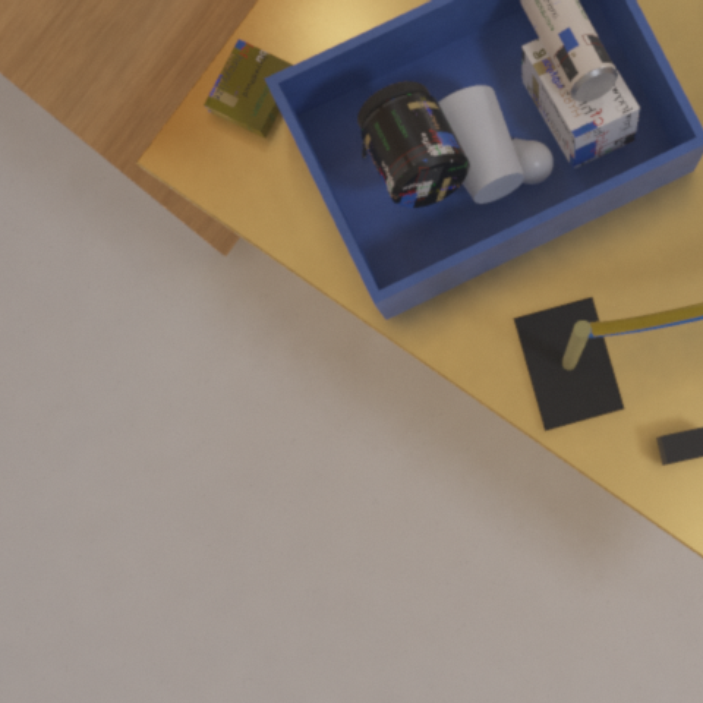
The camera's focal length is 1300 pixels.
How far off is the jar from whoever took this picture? 1.26 meters.
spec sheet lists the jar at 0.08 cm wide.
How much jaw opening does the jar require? I think there's been a mix-up: it looks like 0.08 meters, not 0.08 cm.
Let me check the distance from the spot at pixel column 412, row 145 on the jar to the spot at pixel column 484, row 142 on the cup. 0.1 meters.
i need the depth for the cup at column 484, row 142 1.33 meters.
